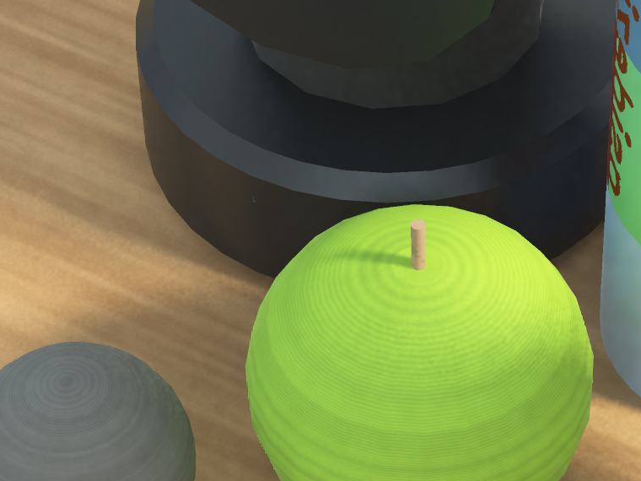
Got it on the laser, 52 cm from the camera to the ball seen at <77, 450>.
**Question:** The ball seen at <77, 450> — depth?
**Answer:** 52 cm

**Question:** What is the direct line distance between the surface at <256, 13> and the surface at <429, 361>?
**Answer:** roughly 8 cm

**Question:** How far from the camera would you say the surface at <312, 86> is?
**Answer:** roughly 59 cm

